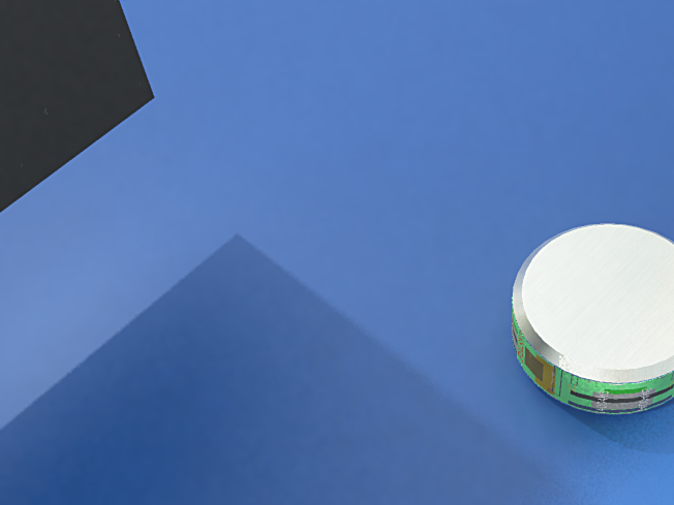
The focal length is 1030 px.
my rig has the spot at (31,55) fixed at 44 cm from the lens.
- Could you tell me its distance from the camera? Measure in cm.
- 44 cm
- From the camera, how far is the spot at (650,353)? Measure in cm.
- Roughly 42.9 cm
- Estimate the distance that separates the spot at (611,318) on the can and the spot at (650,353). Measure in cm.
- Roughly 2.3 cm
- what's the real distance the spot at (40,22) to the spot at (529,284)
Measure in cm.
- Roughly 23.7 cm
